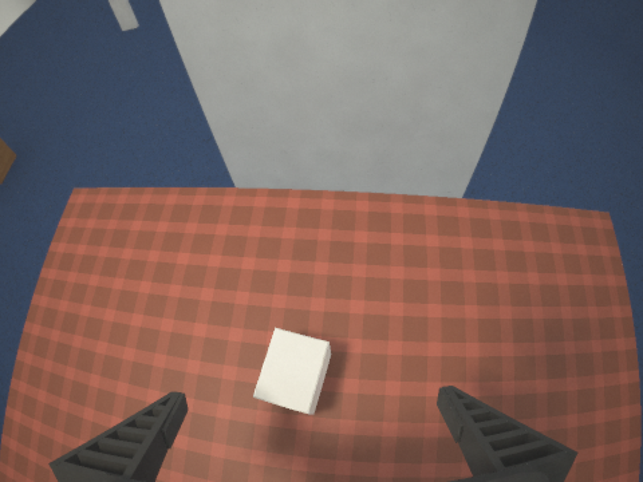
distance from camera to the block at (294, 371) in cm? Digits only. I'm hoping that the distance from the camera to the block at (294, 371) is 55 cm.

21

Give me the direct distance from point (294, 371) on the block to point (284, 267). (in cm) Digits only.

10

